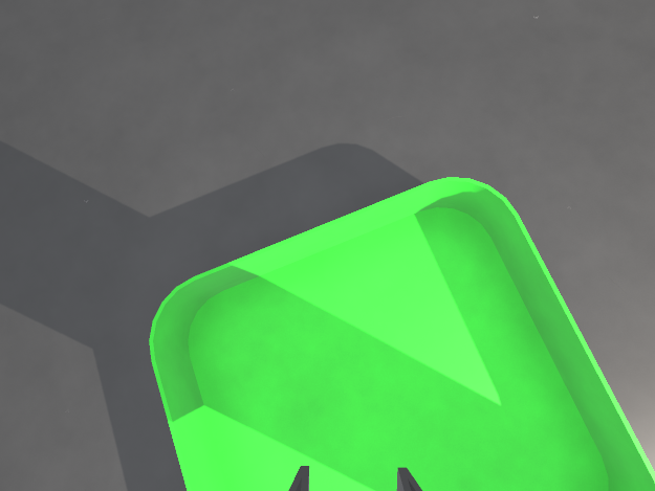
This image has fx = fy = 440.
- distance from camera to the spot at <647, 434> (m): 0.337
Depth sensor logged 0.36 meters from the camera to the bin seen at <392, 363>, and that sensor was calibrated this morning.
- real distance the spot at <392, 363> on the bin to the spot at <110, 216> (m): 0.291
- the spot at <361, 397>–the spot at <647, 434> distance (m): 0.216
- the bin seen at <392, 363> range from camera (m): 0.36
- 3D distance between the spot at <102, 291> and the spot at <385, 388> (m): 0.265
